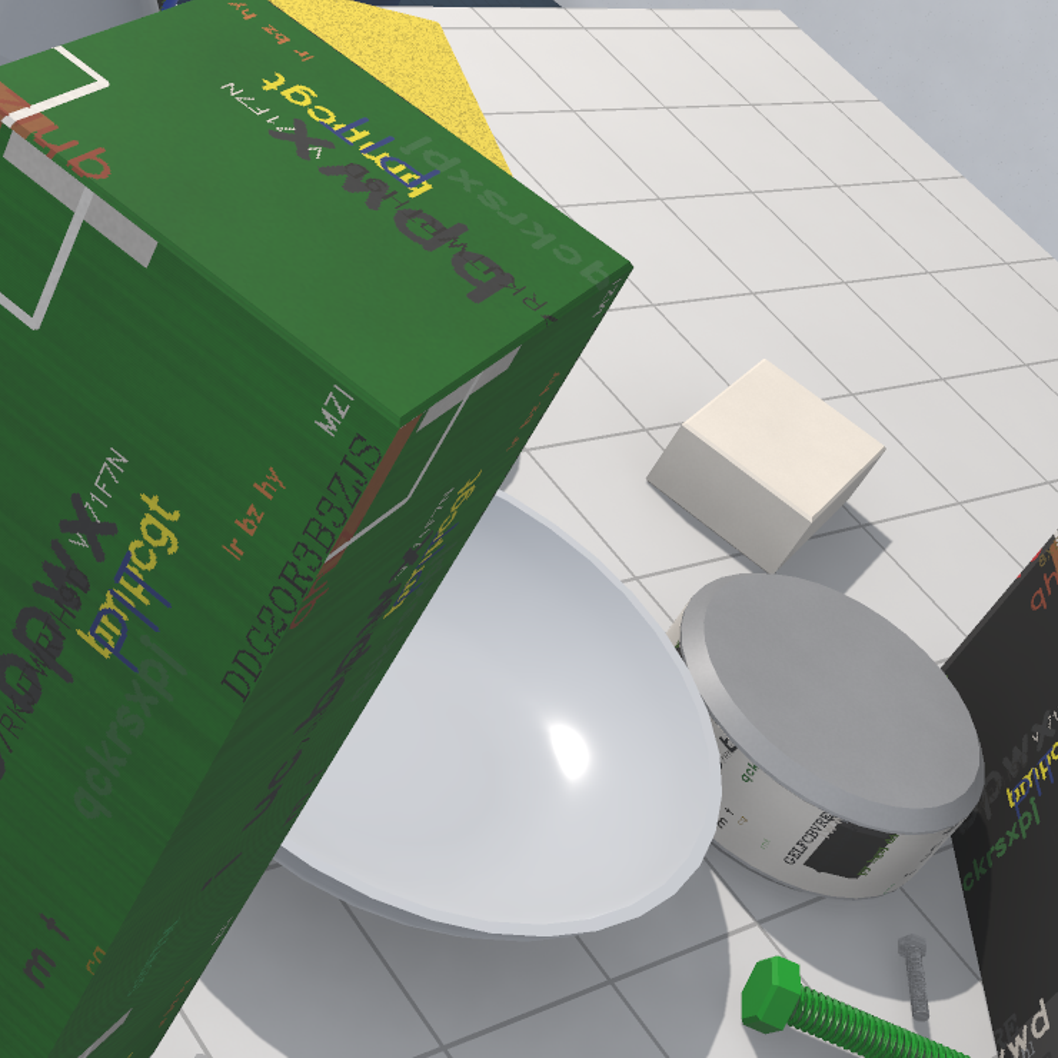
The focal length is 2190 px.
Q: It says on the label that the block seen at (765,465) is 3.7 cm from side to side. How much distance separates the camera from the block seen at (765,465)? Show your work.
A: Physical size = 3.7 cm, as given
Opposite edges: (698, 412), (831, 513)
Apparent size = sqrt((831 - 698)^2 + (513 - 412)^2) = 167 px
Depth = focal length * physical size / apparent size = 2190 * 3.7 / 167 = 48.5 cm
